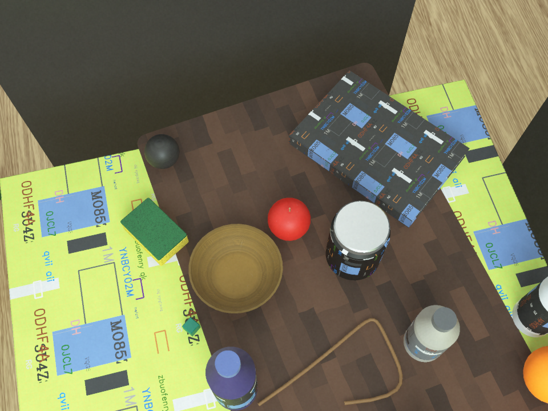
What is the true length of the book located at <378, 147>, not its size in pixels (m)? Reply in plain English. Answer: I'd say 0.246 meters.
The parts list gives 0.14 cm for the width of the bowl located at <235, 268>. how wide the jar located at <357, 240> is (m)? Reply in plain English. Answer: It's about 0.082 meters across.
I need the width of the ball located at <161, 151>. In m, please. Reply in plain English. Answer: That'd be about 0.055 meters.
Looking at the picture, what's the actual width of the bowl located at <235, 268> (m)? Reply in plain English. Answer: 0.14 cm can't be right. It looks like about 0.14 meters.
